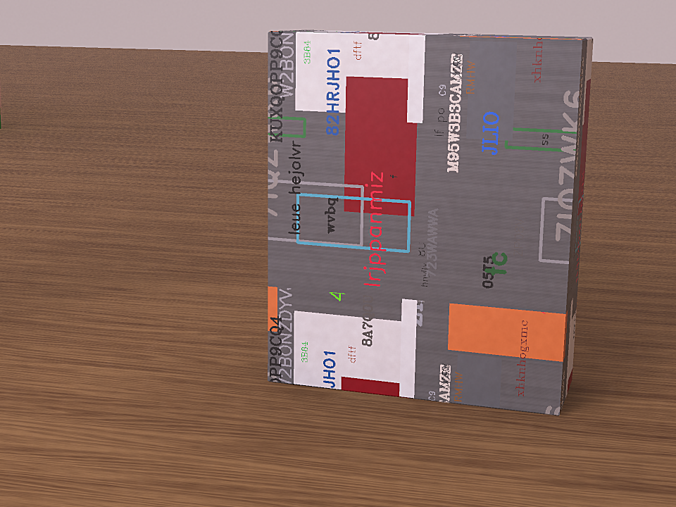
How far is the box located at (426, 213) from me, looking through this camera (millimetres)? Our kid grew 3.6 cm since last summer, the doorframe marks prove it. 578mm
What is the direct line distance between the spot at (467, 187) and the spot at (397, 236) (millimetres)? 46mm
